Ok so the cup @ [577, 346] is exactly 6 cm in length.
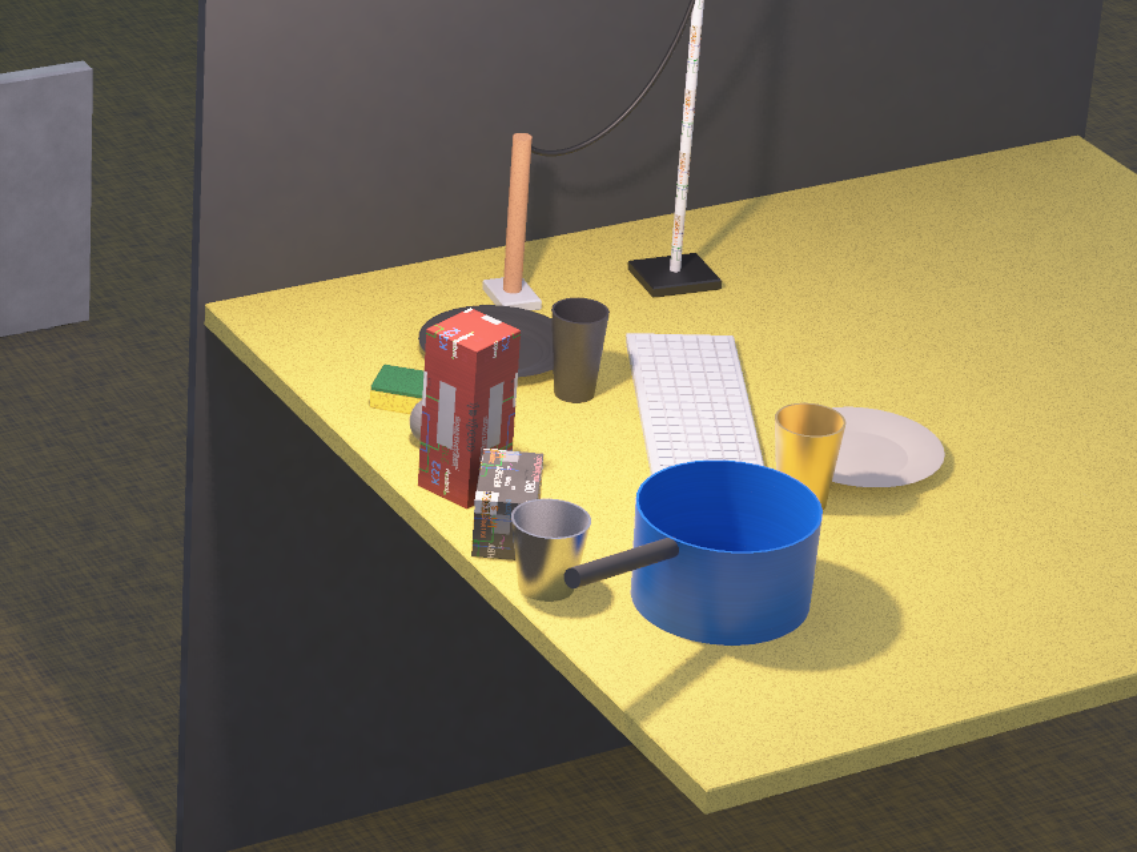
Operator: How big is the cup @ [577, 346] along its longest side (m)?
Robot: 0.06 meters.
